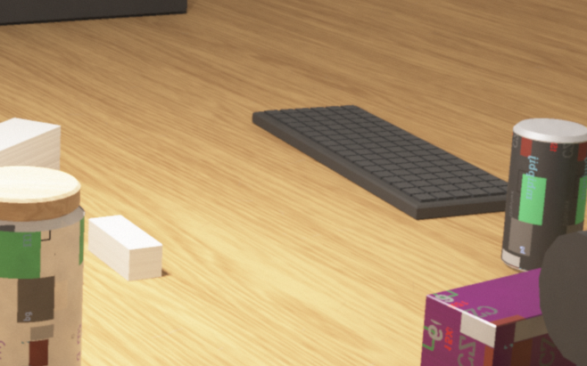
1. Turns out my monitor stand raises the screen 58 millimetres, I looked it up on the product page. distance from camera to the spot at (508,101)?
Roughly 1966 millimetres
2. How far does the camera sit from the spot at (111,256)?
Roughly 1314 millimetres
